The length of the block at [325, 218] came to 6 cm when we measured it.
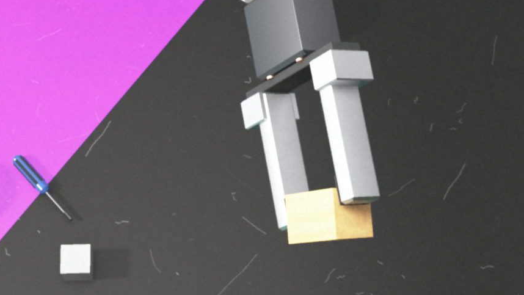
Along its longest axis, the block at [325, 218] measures 6 cm.
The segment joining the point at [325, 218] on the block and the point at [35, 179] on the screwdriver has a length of 50 cm.
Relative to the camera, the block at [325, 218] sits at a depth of 83 cm.
